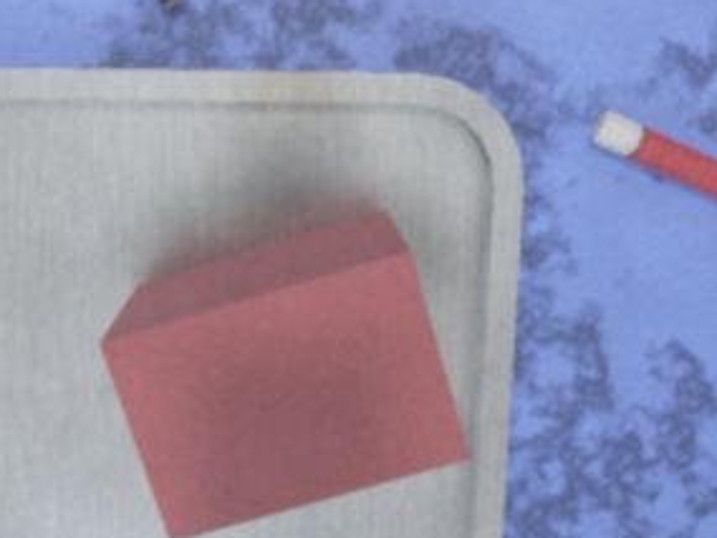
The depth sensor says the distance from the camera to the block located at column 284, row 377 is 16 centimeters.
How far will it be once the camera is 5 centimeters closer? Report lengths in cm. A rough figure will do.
11
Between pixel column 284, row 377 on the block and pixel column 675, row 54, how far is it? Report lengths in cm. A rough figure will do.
10
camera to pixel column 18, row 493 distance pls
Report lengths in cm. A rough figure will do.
20
